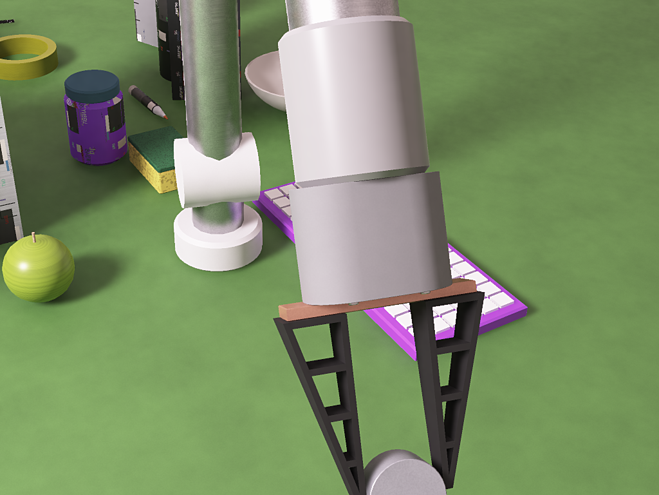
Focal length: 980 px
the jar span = 4.2 inches
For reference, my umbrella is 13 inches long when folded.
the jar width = 2.5 inches
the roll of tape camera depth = 50.9 inches
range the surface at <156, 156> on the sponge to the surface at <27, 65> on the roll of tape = 12.9 inches
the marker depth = 48.8 inches
